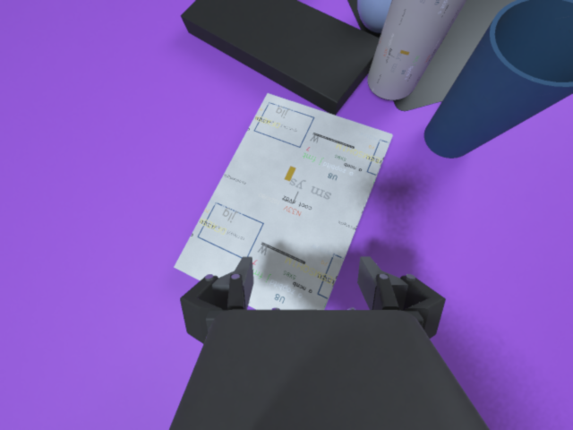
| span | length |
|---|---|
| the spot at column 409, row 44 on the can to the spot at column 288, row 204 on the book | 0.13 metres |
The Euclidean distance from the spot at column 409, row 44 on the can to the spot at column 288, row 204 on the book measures 0.13 metres.
